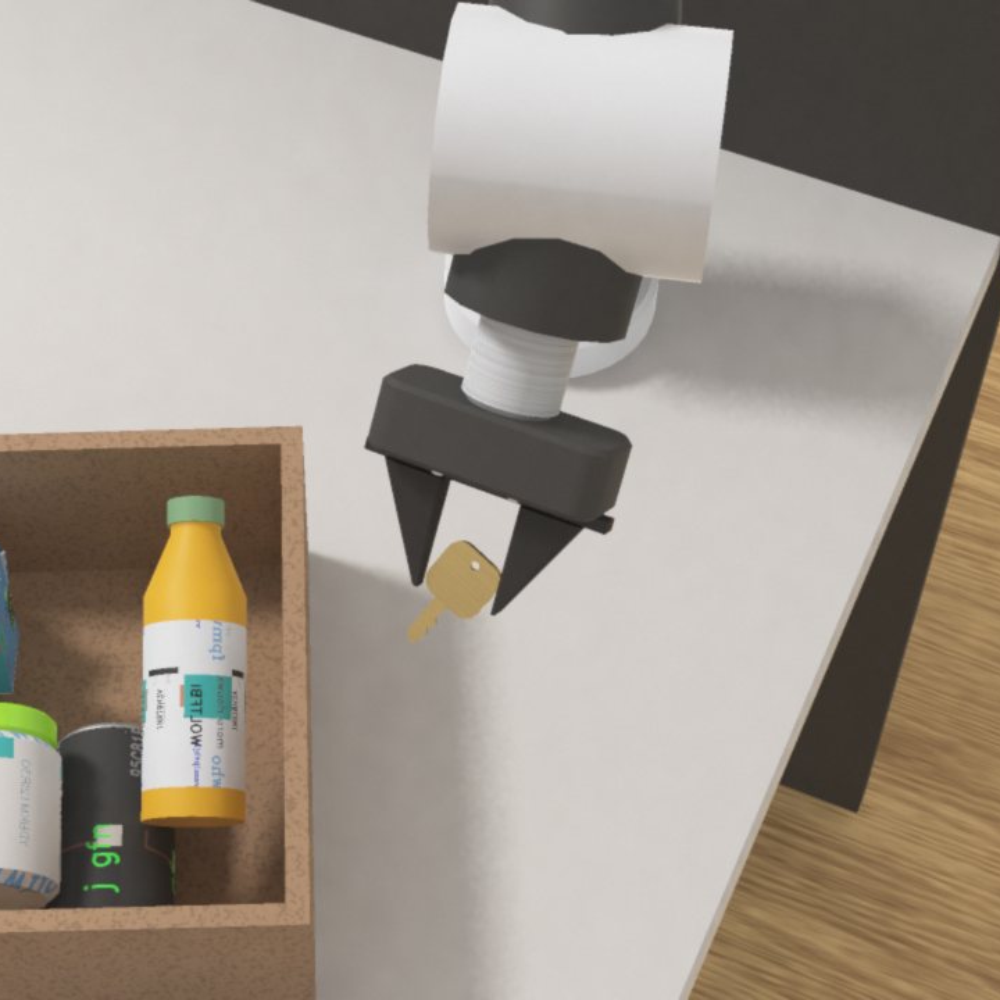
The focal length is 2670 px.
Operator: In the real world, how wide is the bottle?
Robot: 5.2 centimeters
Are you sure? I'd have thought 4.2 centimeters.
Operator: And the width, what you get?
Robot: 5.2 centimeters
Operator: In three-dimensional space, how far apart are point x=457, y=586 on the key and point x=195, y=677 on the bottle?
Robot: 27.5 centimeters
